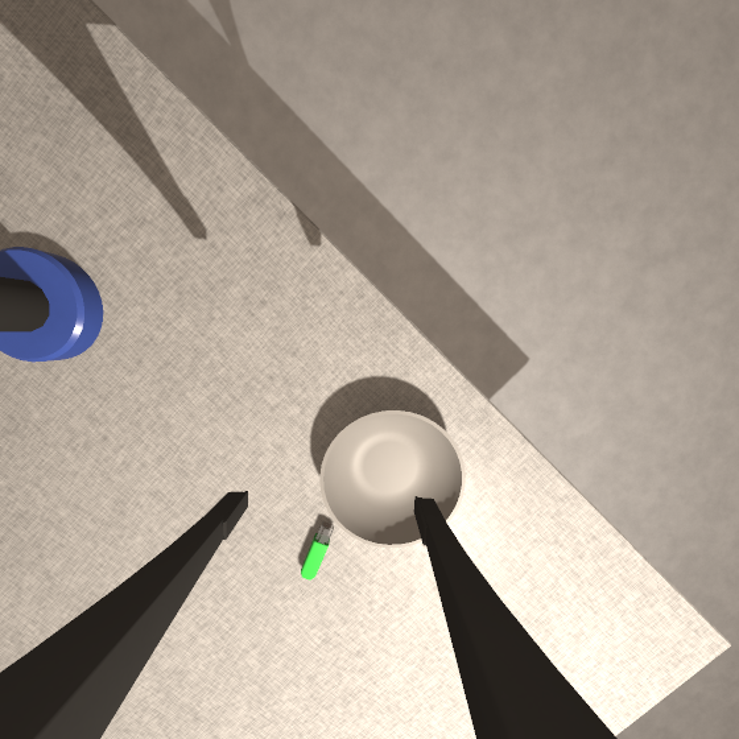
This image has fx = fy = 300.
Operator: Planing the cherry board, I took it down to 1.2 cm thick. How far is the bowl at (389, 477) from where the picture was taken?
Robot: About 27 cm.
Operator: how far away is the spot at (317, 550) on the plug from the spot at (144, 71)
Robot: About 41.8 cm.
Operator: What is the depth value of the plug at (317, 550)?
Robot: About 27 cm.
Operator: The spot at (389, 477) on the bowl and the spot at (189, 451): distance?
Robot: About 18.4 cm.
